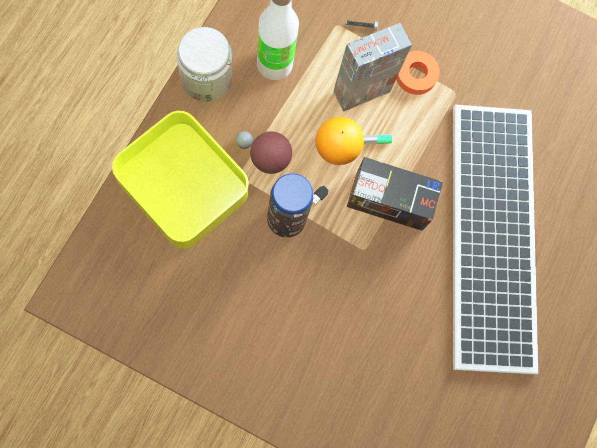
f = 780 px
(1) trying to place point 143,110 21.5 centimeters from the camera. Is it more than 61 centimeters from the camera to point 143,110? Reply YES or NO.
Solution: YES
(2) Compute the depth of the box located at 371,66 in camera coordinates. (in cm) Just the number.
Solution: 115
